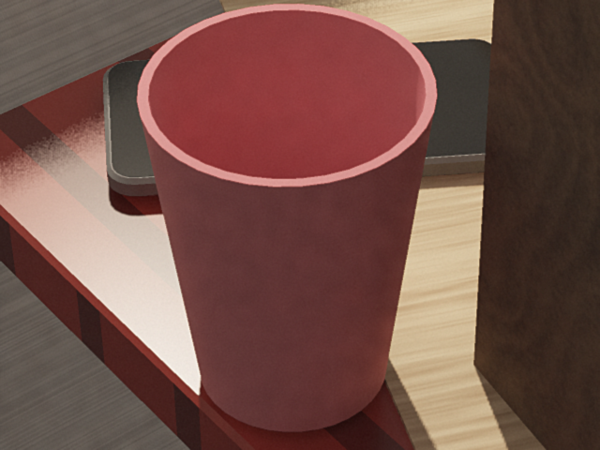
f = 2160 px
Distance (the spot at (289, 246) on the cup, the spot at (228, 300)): 33 mm
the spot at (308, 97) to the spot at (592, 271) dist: 113 mm
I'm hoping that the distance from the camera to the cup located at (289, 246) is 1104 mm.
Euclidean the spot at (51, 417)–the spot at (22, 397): 32 mm
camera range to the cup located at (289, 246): 587 mm
